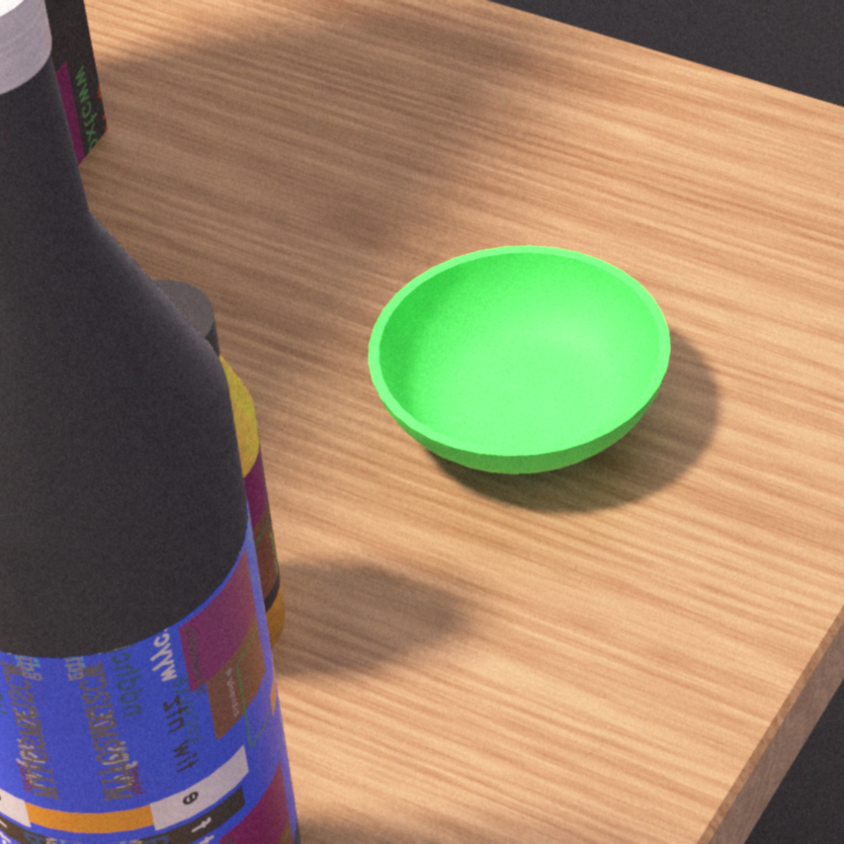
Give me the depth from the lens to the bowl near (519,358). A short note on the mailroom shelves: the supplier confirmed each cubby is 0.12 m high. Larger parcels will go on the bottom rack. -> I'd estimate 0.921 m.
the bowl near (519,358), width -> 0.087 m
